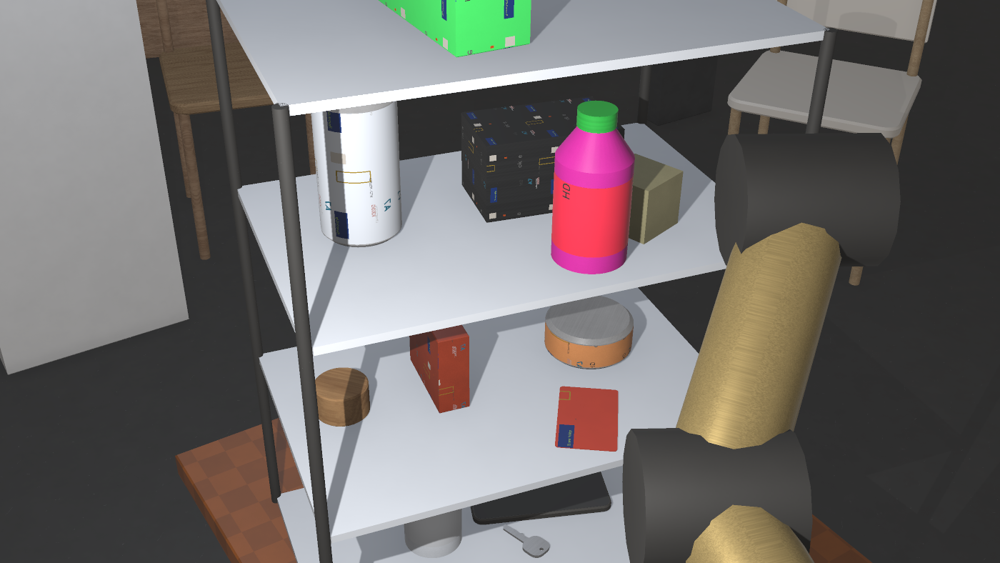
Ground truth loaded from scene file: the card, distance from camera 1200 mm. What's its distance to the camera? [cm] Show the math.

Distance from the camera = 120.0 cm (from the question)
Answer: 120.0 cm
